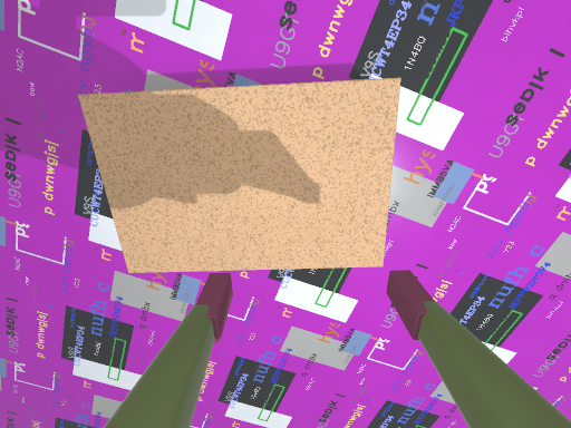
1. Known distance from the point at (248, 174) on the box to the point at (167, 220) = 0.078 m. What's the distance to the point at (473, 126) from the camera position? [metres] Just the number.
0.245
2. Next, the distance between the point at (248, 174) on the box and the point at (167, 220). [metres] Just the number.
0.078
